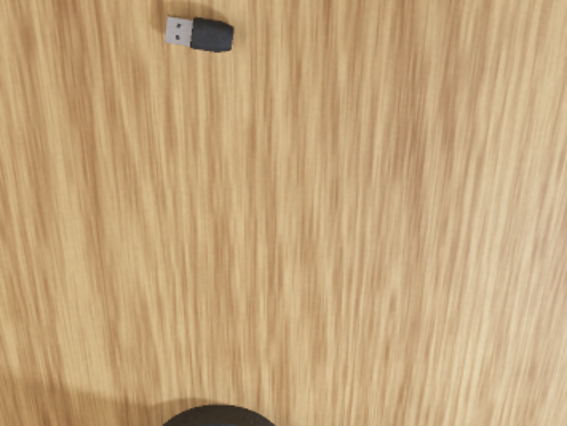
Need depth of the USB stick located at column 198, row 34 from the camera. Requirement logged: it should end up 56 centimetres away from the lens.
34.3 centimetres
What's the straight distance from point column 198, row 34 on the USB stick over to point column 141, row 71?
3.6 centimetres
